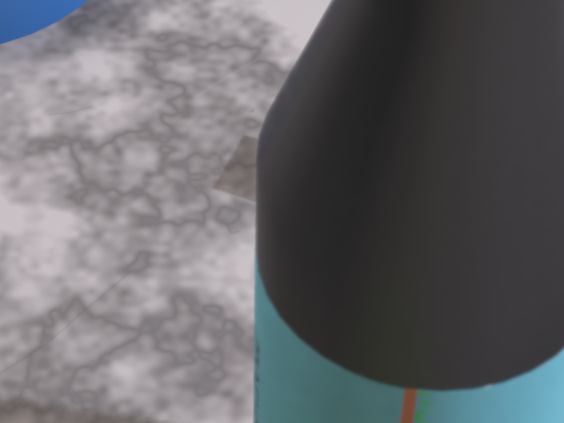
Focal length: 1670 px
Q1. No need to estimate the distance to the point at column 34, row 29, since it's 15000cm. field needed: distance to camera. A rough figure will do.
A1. It looks closer to 49cm, so I'd double-check that 15000cm.

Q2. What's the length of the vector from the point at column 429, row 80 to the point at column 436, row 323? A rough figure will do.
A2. 4cm

